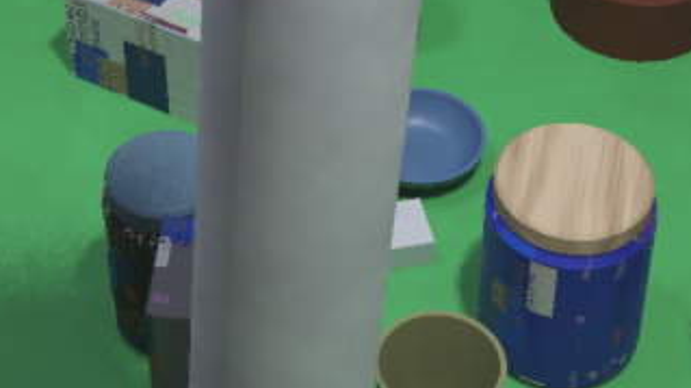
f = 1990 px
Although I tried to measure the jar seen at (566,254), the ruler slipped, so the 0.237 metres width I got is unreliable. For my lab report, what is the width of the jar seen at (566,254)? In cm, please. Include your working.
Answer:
Depth ≈ 102.9 cm
Edge pixels: (481, 249), (649, 261)
Size in pixels = √((649 - 481)² + (261 - 249)²) = 168 px
Actual size = depth × size in pixels / focal length = 102.9 × 168 / 1990 = 8.7 cm
